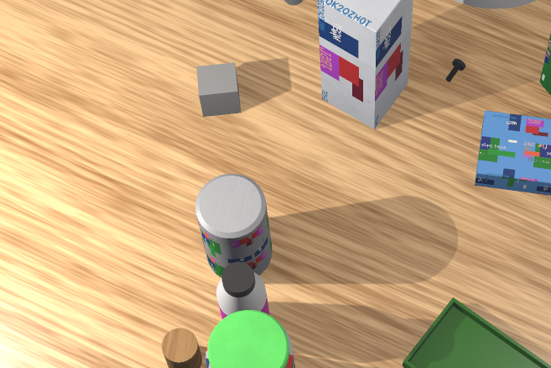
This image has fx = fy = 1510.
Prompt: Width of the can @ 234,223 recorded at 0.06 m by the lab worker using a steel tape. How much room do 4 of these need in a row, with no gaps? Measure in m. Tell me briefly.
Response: That comes to 0.24 m.

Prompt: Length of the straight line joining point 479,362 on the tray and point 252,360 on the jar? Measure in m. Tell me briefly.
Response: Between point 479,362 on the tray and point 252,360 on the jar, the distance is 0.23 m.

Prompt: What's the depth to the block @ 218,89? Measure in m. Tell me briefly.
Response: Seen from the camera, the block @ 218,89 lies at a depth of 1.46 m.

